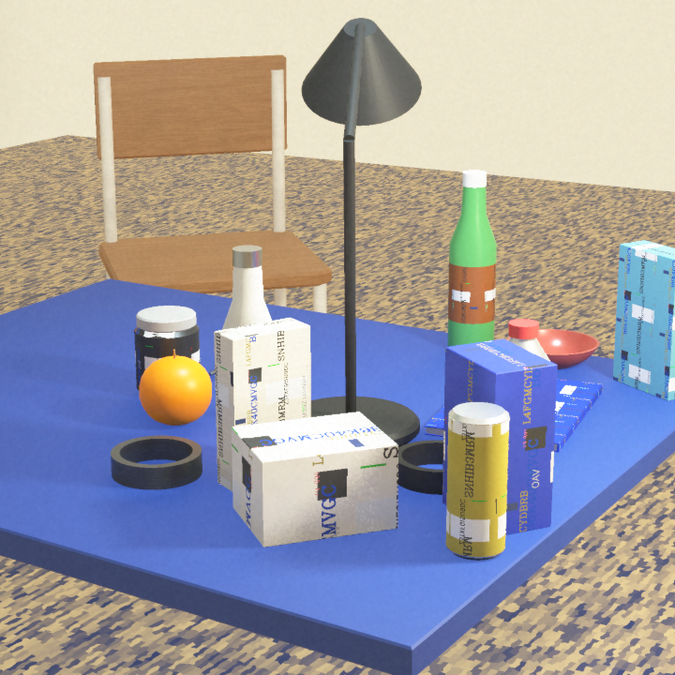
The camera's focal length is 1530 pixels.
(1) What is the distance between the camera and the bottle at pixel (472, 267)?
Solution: The camera is 1.93 metres from the bottle at pixel (472, 267).
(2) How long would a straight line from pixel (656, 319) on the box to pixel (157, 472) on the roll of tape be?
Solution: Estimated: 0.63 metres.
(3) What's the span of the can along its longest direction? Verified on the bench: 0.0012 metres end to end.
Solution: It looks closer to 0.14 metres, so I'd double-check that 0.0012 metres.
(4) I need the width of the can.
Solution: 0.05 metres or so.
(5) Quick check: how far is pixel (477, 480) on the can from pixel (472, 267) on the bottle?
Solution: It comes to 0.64 metres.
